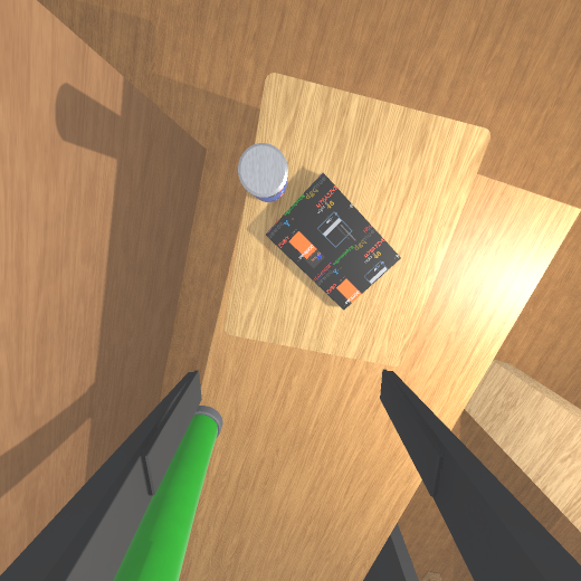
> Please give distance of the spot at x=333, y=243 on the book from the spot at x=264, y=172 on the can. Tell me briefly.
Looks like 187 mm.
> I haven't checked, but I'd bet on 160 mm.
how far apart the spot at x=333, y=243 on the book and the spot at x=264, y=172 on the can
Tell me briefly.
They're about 187 mm apart.
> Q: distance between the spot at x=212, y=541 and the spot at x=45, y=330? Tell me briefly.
Straight line: 717 mm.
